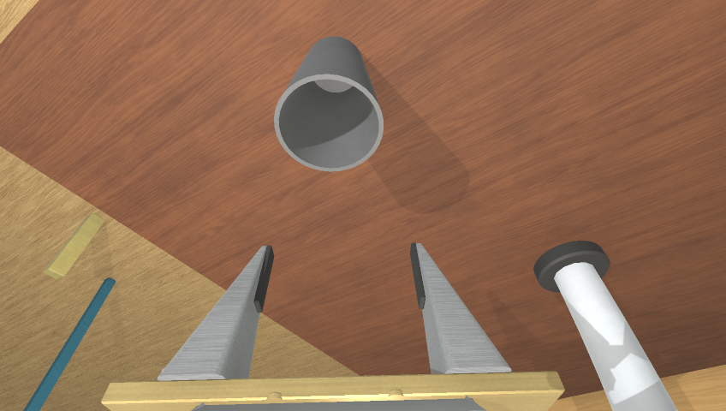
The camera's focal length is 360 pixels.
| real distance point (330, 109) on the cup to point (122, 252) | 167.3 centimetres |
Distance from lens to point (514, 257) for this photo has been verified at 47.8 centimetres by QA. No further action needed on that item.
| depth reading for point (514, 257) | 47.8 centimetres |
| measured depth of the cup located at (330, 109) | 29.4 centimetres |
